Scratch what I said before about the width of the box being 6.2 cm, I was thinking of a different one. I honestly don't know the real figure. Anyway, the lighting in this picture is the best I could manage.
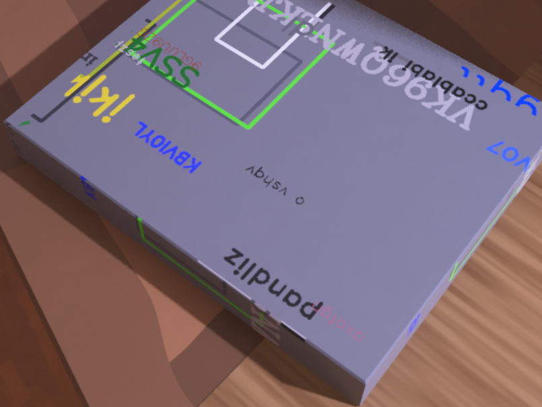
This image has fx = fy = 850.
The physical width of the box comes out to 18.4 cm.
